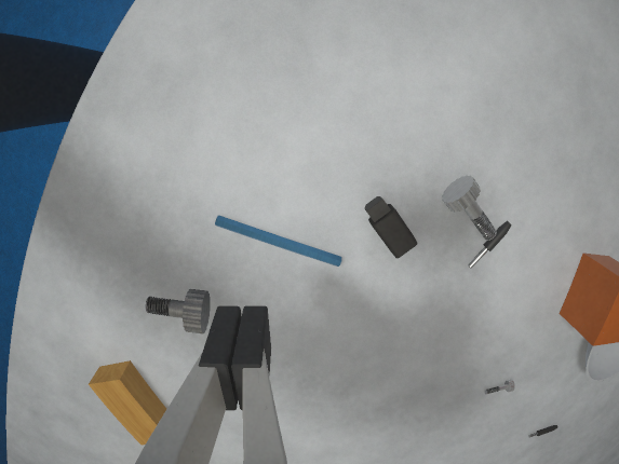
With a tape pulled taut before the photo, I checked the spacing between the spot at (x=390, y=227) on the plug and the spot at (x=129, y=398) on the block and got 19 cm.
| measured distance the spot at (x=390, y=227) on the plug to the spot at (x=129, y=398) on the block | 19 cm |
